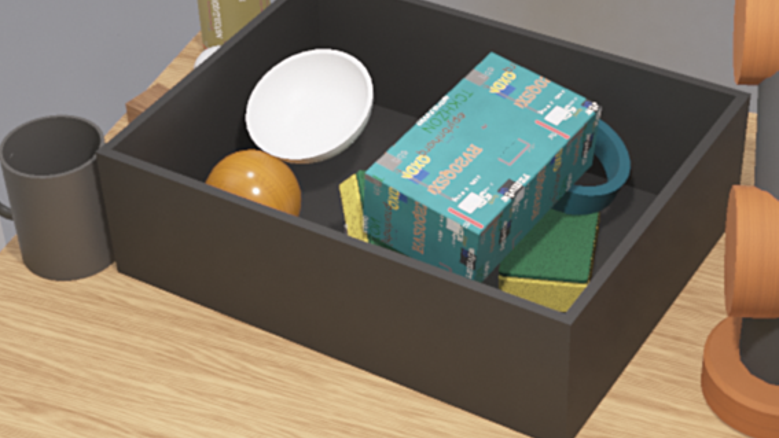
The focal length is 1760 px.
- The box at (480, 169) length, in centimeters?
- 17 centimetres.
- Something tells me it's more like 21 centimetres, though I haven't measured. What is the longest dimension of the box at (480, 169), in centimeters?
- Around 17 centimetres, longest side.
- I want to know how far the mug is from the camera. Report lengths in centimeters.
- That's 135 centimetres.
